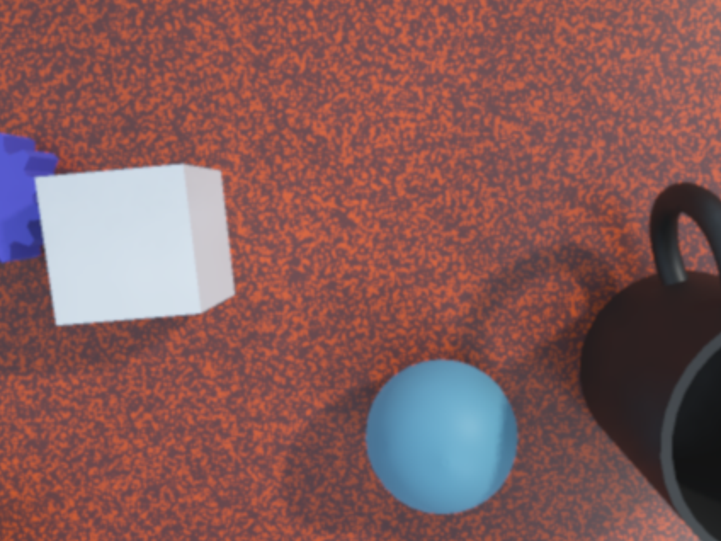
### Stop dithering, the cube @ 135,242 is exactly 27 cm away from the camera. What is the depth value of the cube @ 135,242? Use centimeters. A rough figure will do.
27

